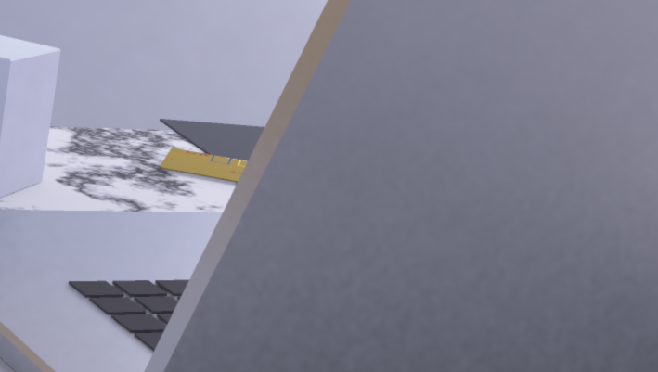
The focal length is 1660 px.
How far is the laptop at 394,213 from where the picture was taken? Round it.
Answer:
48 centimetres
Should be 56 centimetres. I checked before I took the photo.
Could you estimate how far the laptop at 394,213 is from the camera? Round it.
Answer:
56 centimetres
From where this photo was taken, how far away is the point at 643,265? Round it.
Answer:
65 centimetres
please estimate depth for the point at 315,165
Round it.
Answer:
53 centimetres
